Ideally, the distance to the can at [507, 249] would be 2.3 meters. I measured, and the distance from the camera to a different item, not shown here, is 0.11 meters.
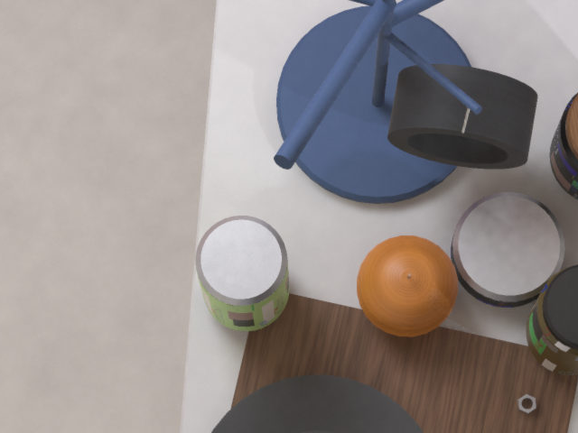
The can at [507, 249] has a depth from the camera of 1.75 meters.
